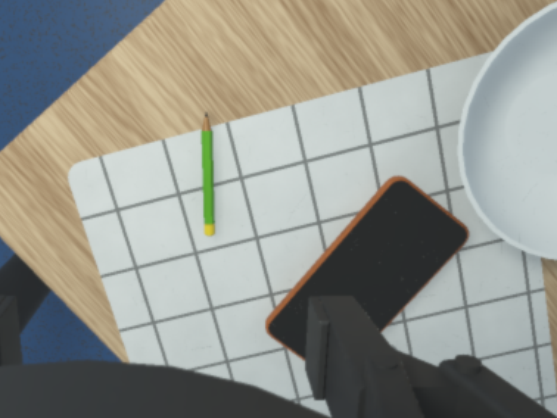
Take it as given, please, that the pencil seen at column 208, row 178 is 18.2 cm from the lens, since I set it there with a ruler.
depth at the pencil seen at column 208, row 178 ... 18.2 cm
